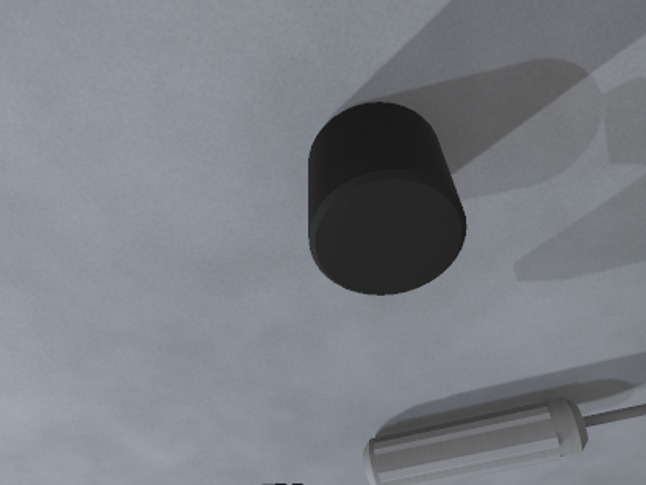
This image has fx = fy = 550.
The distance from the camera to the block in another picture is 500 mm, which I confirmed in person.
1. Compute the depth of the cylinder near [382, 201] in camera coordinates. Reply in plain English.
About 97 mm from the camera.
